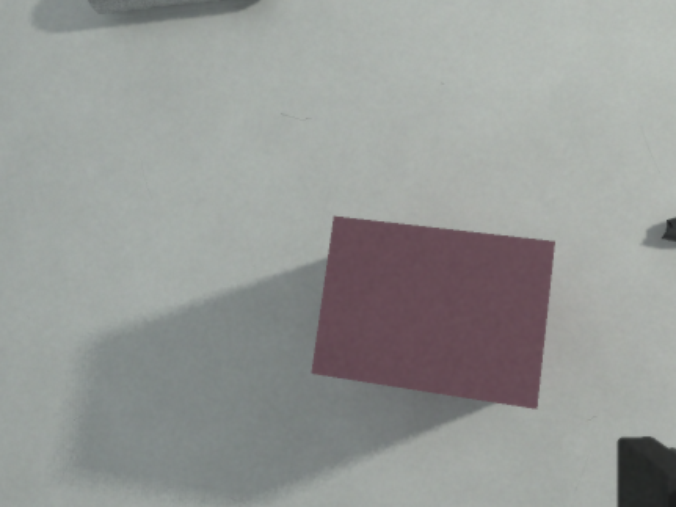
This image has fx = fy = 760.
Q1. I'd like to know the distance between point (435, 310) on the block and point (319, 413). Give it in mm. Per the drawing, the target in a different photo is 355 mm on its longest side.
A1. 80 mm

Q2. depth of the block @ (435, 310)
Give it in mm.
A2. 188 mm

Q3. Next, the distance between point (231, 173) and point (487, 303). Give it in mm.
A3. 116 mm

